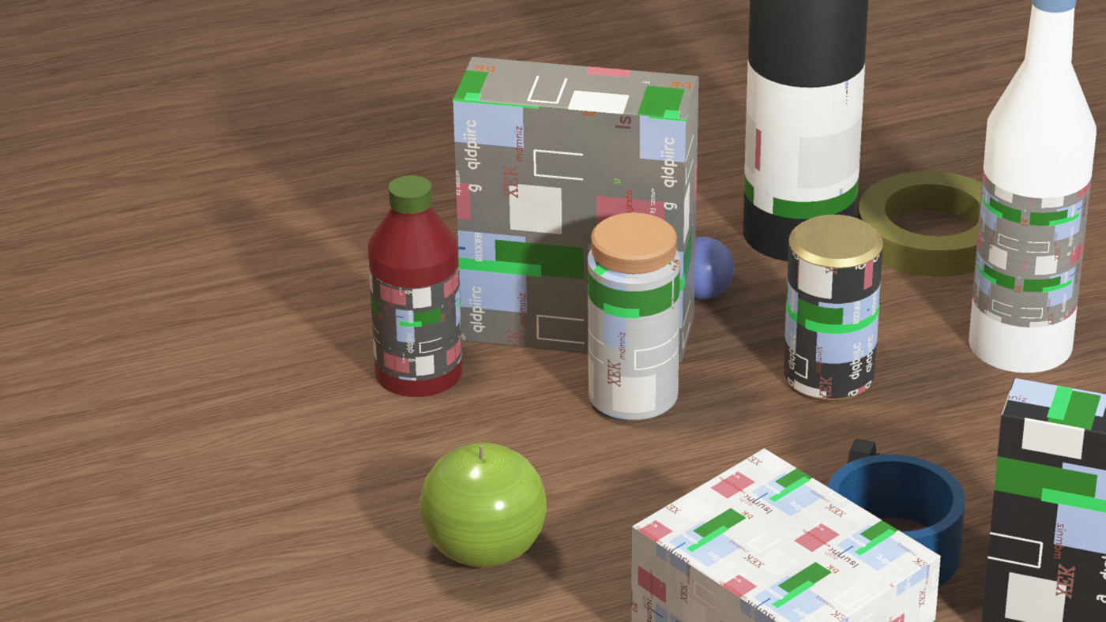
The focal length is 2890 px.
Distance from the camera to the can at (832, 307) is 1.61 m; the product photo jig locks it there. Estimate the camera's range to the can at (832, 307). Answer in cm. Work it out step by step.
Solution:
Distance ≈ 161.0 cm (from the question)
No estimate is needed, so the answer is 161.0 cm.
